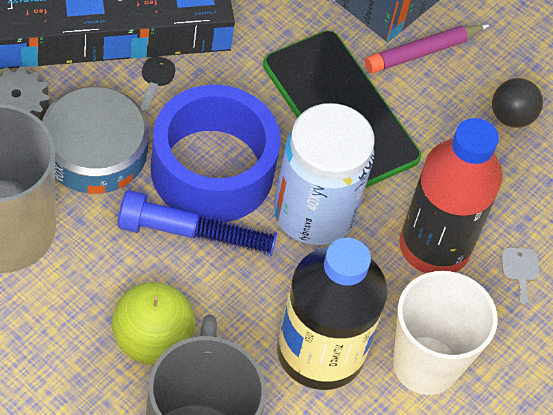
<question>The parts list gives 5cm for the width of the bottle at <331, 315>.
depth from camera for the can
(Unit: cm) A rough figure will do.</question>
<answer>100cm.</answer>
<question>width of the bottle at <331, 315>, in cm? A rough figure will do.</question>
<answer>5cm wide.</answer>
